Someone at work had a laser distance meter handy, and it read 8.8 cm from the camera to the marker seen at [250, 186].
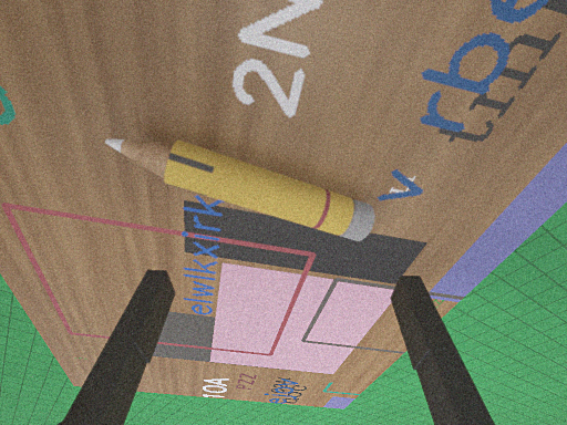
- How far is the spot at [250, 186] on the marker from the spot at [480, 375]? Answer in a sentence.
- The distance from the spot at [250, 186] on the marker to the spot at [480, 375] is 24.2 cm.
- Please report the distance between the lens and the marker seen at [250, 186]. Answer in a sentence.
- Relative to the camera, the marker seen at [250, 186] sits at a depth of 8.8 cm.
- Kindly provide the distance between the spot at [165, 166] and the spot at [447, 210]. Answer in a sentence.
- A straight line from the spot at [165, 166] to the spot at [447, 210] would be 10.7 cm long.
